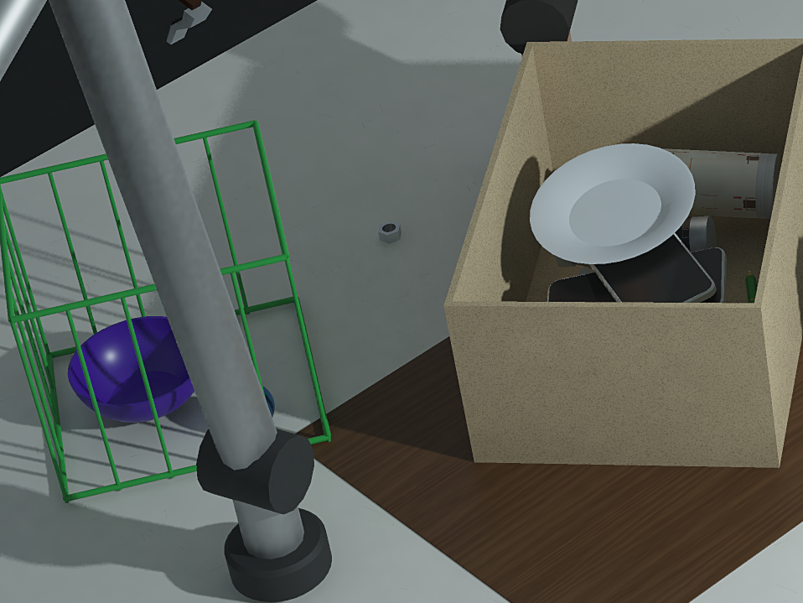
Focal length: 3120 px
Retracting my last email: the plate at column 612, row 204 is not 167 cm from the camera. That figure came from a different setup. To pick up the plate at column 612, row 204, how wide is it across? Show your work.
Depth ≈ 267.8 cm
Edge pixels: (531, 226), (693, 180)
Size in the image = √((693 - 531)² + (226 - 180)²) = 168 px
Physical size = depth × size in the image / focal length = 267.8 × 168 / 3120 = 14.4 cm
